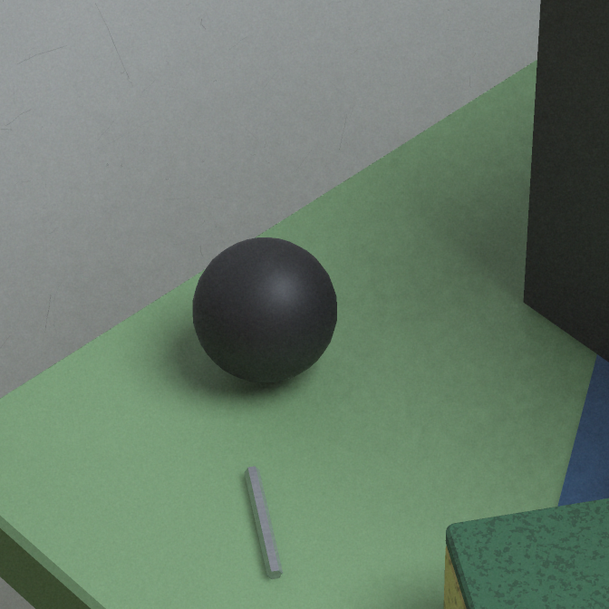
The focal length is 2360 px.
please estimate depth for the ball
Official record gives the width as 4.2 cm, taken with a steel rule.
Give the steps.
Actual span ≈ 4.2 cm (your figure)
Edges: (192, 310), (336, 310)
Span in the image = 336 - 192 = 144 px
Distance = focal length × actual span / span in the image = 2360 × 4.2 / 144 = 68.8 cm
